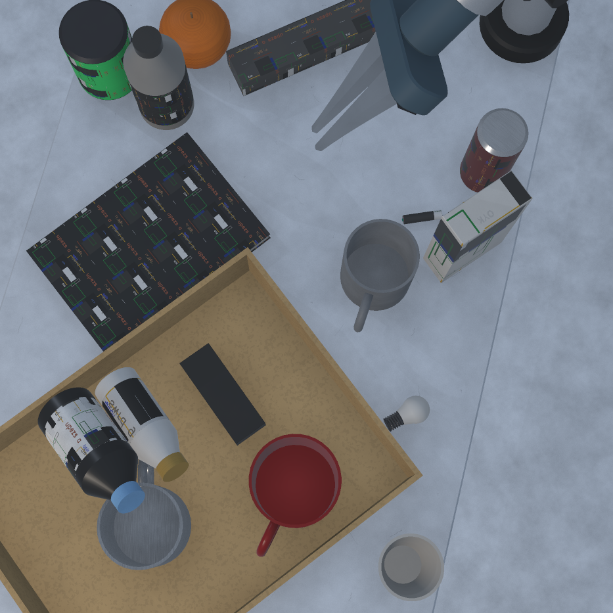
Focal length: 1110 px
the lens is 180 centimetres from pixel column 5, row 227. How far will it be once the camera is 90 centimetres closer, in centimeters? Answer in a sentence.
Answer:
That would be 90 centimetres.
